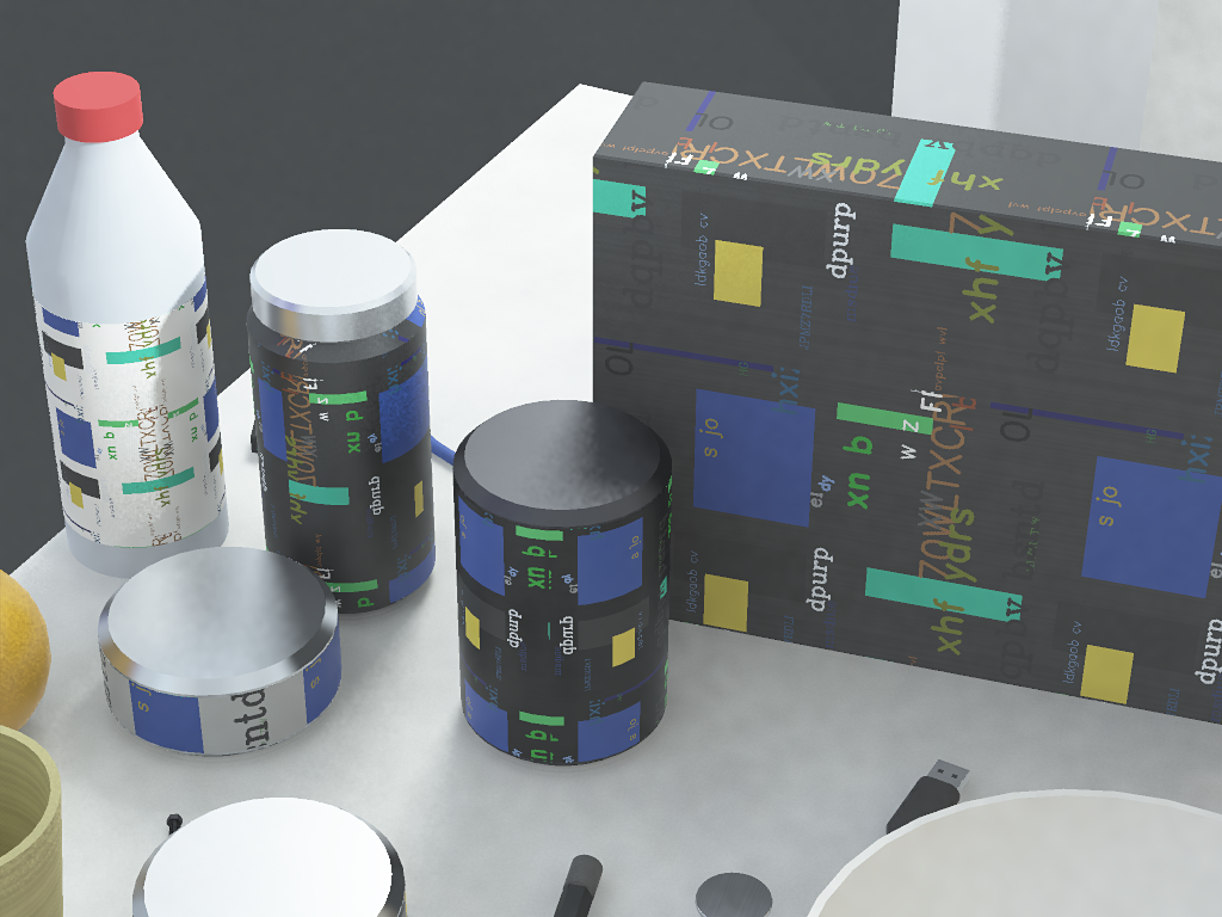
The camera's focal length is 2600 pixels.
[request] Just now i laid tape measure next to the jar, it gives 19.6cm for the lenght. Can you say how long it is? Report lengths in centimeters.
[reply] 19.6
